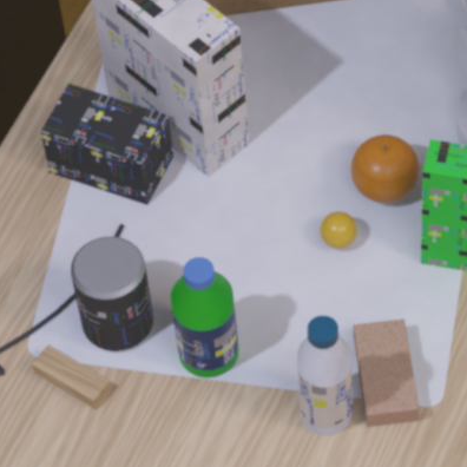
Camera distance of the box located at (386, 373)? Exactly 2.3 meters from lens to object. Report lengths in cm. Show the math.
Distance ≈ 230.0 cm (as stated)
There's nothing to calculate: the depth is 230.0 cm.
